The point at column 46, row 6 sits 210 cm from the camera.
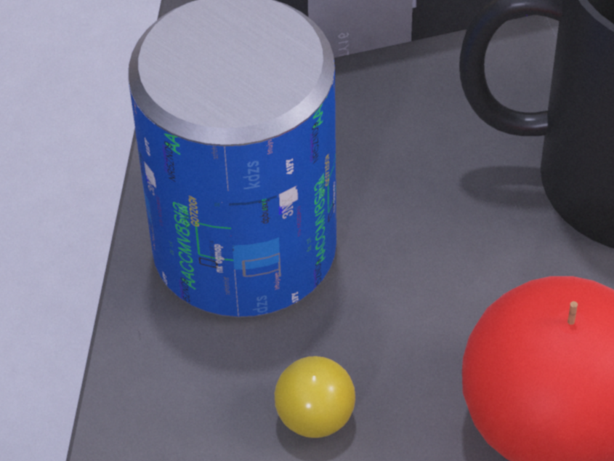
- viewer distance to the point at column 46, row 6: 210 cm.
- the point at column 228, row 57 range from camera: 63.4 cm.
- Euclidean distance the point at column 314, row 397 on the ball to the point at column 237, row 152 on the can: 9.4 cm.
